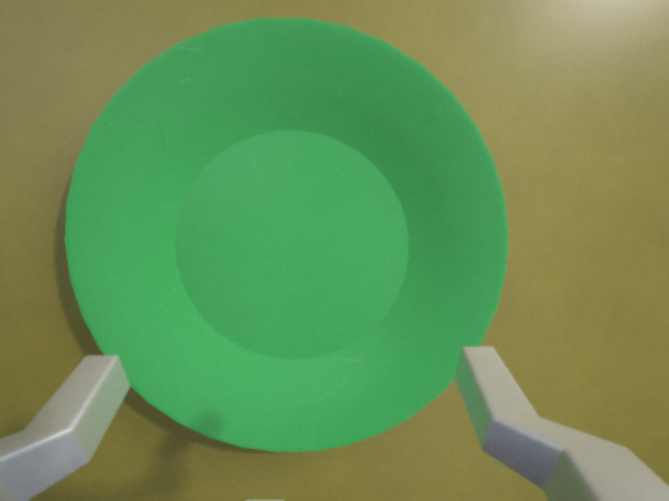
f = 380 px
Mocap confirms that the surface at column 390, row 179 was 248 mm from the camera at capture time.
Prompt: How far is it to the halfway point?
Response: Going by the figure you gave, it's 124 mm.

